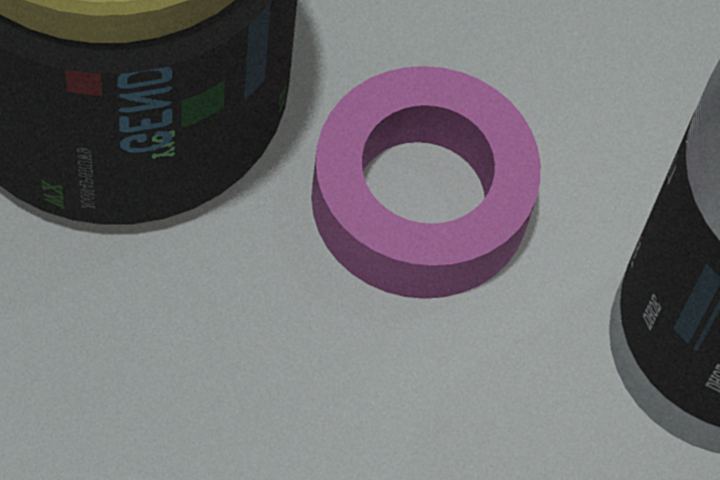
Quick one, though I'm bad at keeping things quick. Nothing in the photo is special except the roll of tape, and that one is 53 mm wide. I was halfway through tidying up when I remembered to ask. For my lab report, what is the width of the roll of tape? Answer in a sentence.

For the roll of tape, the width is 53 mm.

